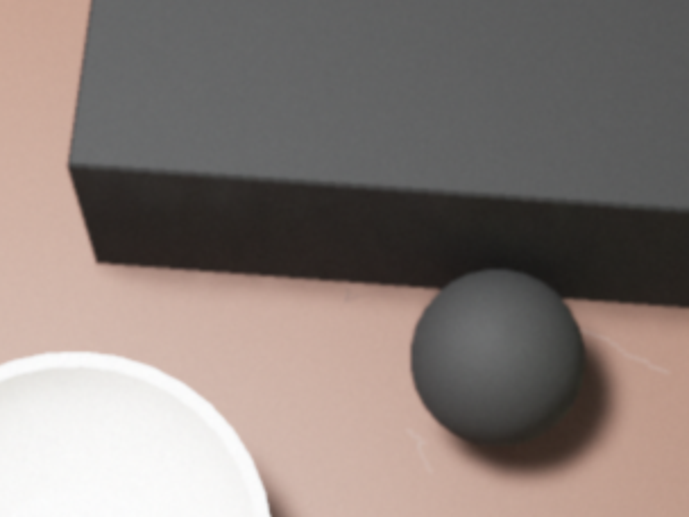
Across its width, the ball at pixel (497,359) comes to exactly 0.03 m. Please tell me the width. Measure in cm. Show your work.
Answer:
Physical span = 3.0 cm (your figure)
So the width is 3.0 cm.
